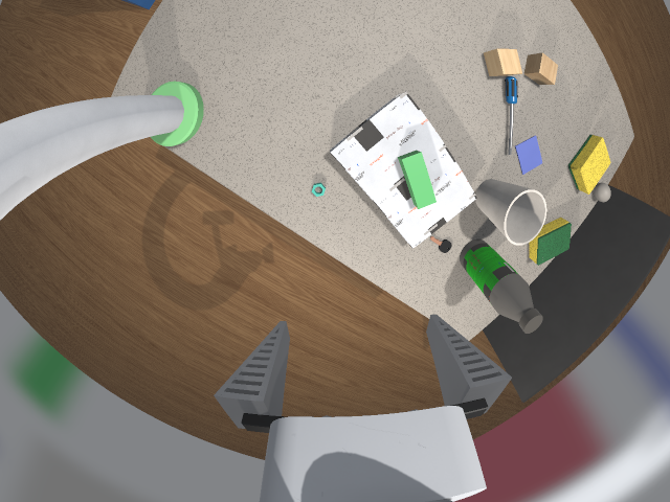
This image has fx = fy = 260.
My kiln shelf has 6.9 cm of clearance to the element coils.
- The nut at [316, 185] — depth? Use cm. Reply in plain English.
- Roughly 32.8 cm from the viewpoint.
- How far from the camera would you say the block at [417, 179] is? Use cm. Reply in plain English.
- I'd say 28.7 cm.
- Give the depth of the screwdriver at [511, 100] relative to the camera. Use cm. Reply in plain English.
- About 26.2 cm from the camera.
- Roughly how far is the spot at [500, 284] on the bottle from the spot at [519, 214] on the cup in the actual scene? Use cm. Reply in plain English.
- 11.1 cm
